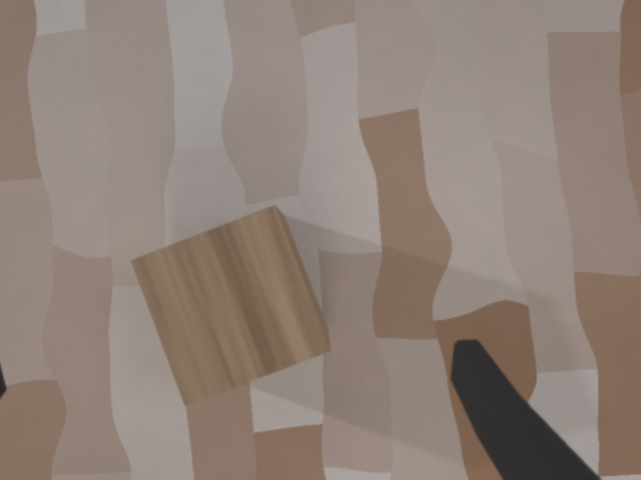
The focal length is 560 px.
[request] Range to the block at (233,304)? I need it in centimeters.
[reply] About 15.3 centimeters.
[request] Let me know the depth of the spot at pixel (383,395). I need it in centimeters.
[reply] About 19.5 centimeters.
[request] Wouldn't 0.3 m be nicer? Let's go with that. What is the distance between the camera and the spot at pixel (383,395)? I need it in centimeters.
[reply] About 19.5 centimeters.
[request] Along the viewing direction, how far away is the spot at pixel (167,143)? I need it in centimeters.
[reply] About 19.7 centimeters.
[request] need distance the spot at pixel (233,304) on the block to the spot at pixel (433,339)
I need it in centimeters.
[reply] About 7.7 centimeters.
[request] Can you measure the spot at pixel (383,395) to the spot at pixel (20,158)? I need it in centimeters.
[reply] About 15.3 centimeters.
